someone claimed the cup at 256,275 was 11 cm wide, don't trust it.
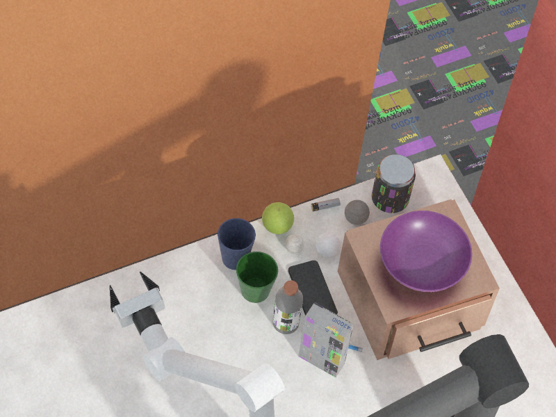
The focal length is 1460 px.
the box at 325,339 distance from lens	300 cm
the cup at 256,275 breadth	9 cm
